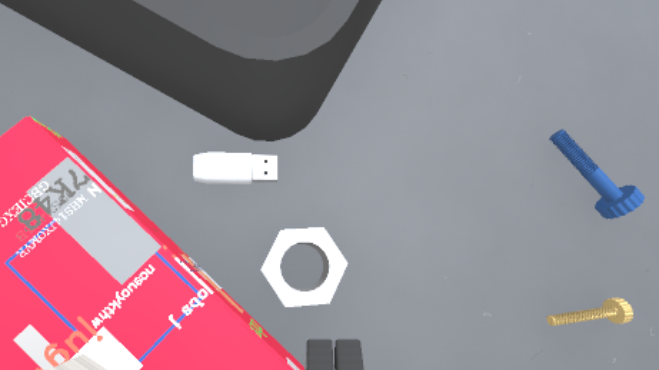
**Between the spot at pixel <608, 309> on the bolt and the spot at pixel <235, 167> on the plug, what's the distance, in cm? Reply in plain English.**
I get 19.1 centimeters.

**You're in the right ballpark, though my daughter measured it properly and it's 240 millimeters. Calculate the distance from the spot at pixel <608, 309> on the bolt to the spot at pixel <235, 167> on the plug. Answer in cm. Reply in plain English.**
24 centimeters

